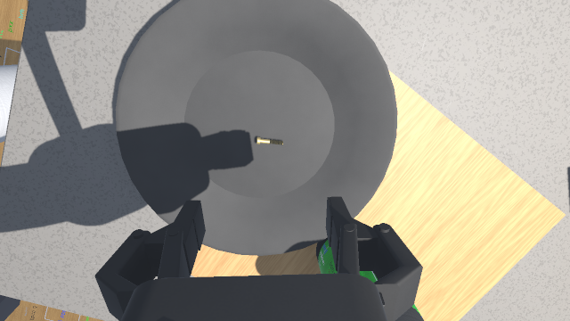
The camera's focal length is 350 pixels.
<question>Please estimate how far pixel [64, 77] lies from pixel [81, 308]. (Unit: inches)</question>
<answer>8.9</answer>
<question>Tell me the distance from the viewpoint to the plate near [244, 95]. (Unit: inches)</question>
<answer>11.3</answer>
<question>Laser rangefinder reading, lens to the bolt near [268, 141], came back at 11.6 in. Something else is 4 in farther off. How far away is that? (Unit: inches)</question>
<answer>15.6</answer>
